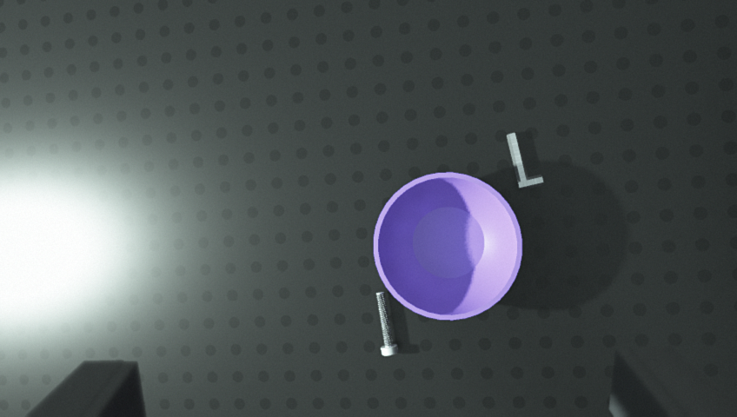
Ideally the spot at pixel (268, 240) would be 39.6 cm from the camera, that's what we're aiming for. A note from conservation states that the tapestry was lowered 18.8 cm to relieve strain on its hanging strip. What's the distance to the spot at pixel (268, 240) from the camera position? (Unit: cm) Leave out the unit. 41.4
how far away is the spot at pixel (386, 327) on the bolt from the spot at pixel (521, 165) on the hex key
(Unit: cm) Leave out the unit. 14.2
